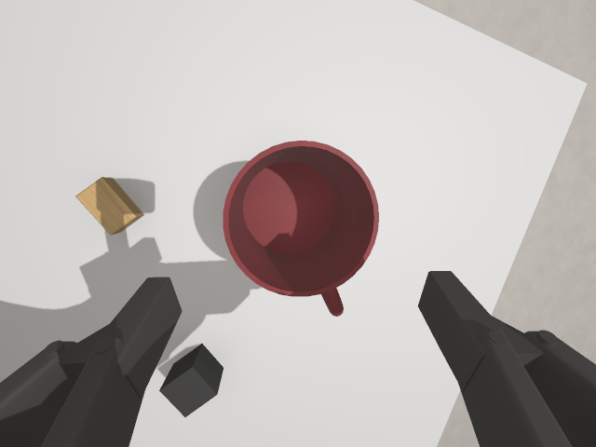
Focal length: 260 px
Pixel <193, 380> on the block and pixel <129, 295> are 9.3 cm apart.
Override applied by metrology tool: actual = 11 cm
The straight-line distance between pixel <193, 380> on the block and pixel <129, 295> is 11 cm.
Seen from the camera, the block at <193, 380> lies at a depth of 25.6 cm.
